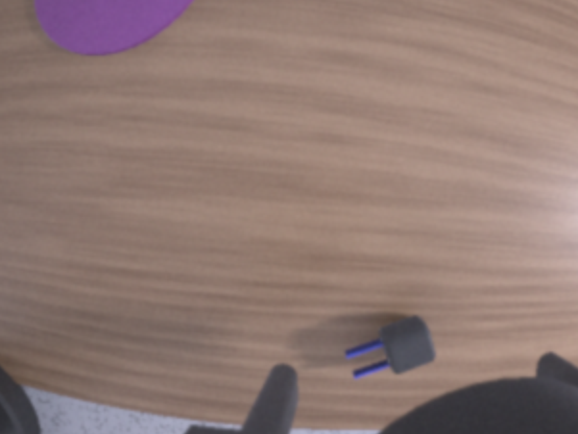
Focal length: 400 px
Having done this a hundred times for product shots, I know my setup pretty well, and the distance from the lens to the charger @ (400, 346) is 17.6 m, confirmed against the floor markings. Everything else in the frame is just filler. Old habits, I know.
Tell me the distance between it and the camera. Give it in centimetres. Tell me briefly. About 17.6 cm, going by the photo. Is 17.6 m a typo?
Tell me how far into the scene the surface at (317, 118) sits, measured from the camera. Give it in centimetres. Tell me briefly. About 18.3 cm.
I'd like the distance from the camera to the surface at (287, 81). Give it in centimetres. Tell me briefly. Close to 18.1 cm.
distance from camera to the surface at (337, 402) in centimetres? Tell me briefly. It's about 20.3 cm away.
